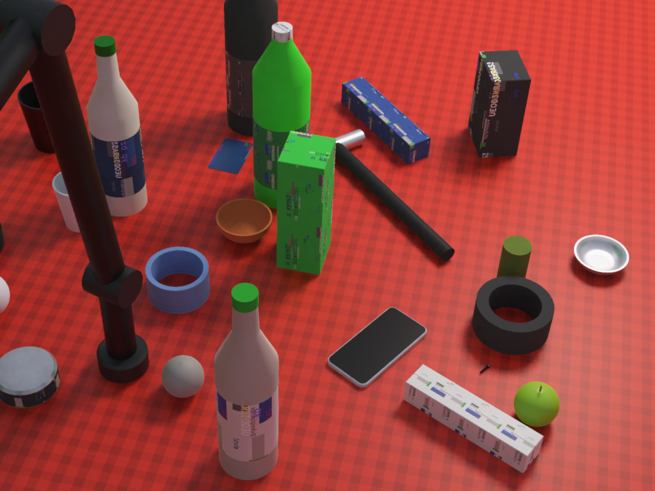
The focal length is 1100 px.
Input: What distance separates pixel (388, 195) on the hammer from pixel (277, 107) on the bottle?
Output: 0.25 m
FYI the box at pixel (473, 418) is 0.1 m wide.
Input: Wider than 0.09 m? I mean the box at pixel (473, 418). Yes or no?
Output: yes
